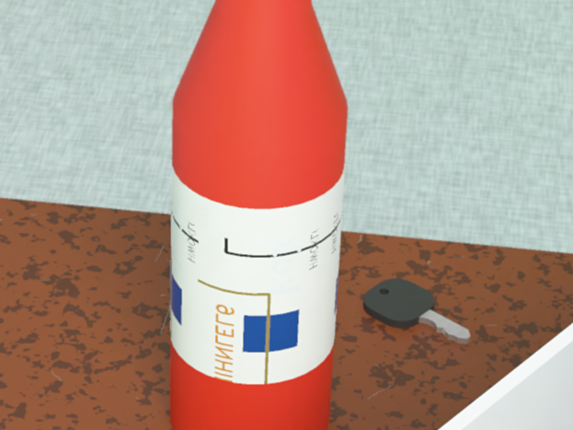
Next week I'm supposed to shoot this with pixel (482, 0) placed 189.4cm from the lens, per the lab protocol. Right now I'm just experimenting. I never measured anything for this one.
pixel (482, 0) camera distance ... 274.8cm
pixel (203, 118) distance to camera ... 74.2cm
